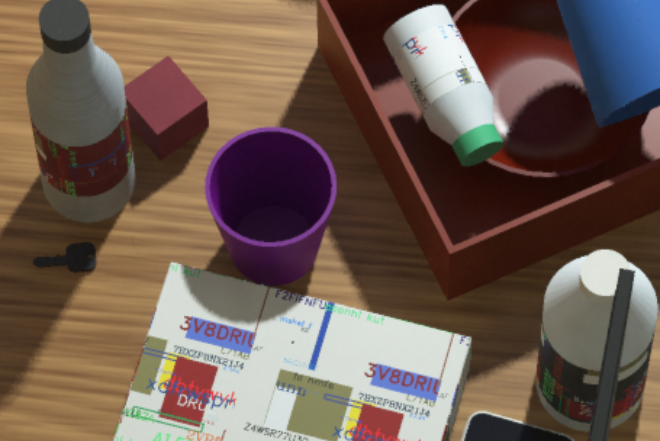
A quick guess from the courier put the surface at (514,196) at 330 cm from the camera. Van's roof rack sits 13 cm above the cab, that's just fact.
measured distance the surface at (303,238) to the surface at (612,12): 24 cm
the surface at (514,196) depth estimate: 251 cm
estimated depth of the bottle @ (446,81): 245 cm
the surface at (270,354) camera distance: 241 cm
